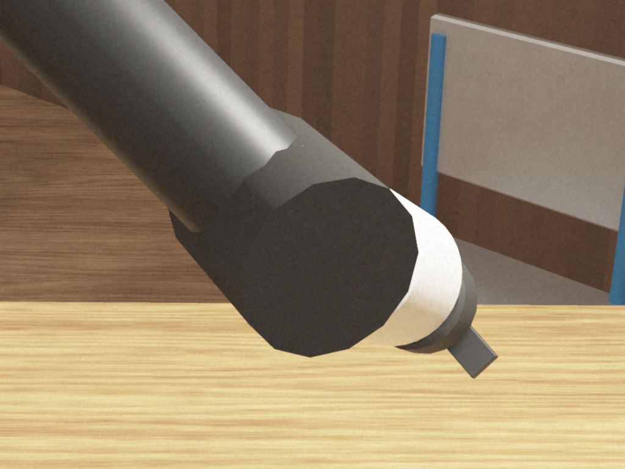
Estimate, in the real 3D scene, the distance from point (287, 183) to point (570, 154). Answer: 168.7 centimeters.
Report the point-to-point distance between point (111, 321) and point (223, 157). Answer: 67.1 centimeters.
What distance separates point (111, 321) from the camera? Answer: 117.2 centimeters.
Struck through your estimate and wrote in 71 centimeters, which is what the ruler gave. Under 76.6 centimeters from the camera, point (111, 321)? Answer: Yes.
